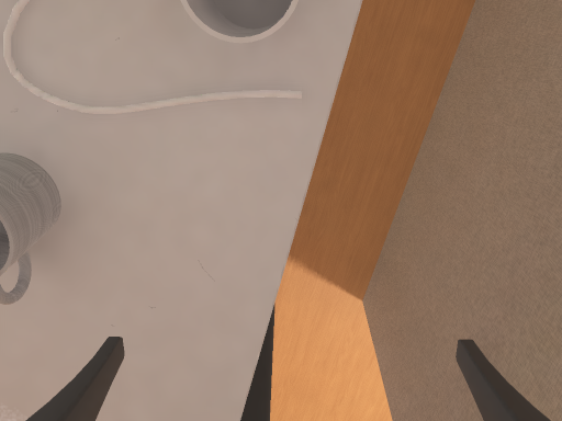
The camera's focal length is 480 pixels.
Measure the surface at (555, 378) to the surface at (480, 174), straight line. roughly 40 cm
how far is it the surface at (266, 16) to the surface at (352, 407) roughly 143 cm
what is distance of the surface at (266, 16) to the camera roughly 36 cm
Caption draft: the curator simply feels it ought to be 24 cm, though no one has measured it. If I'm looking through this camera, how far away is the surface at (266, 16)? roughly 36 cm
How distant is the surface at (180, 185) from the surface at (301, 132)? roughly 11 cm
